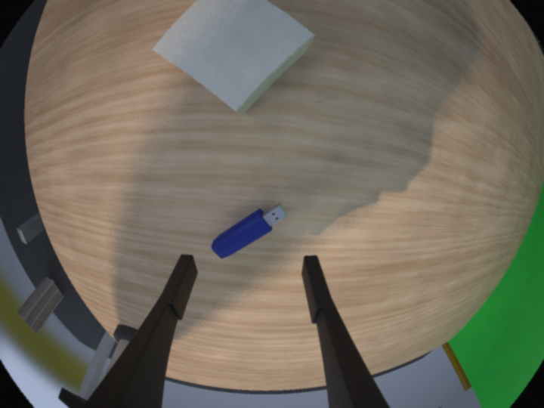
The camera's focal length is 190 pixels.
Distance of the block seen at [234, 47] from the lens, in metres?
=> 0.061
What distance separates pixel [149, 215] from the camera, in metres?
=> 0.119
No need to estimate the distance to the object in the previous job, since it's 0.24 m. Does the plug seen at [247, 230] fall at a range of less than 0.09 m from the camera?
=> Nope
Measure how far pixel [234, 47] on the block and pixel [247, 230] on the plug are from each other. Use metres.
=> 0.094
